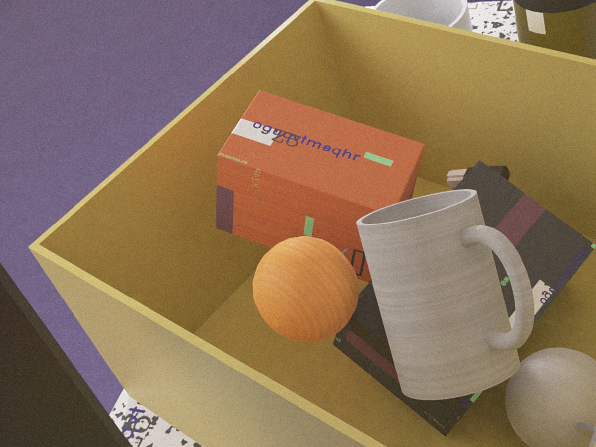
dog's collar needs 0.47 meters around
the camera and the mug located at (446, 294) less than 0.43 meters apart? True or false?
False
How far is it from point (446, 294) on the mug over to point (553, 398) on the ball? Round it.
0.11 meters
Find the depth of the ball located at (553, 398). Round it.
0.59 meters
